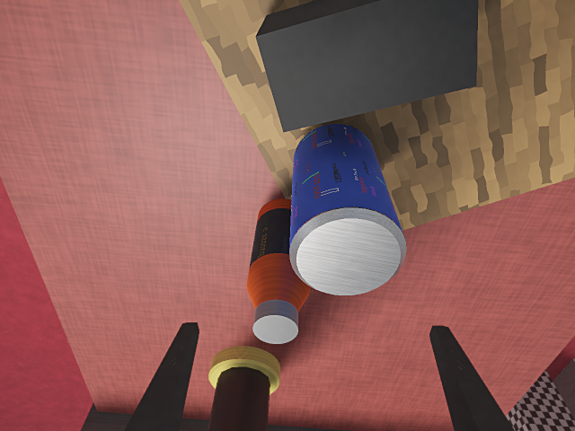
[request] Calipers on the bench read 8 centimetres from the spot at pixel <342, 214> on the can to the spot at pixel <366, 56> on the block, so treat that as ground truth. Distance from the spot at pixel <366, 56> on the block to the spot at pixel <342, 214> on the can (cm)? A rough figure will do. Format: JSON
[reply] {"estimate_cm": 8}
